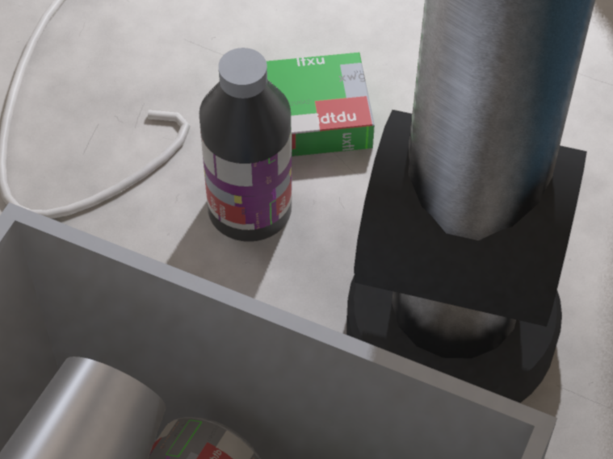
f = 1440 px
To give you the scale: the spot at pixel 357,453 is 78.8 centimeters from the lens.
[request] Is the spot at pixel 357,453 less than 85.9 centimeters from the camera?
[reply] Yes
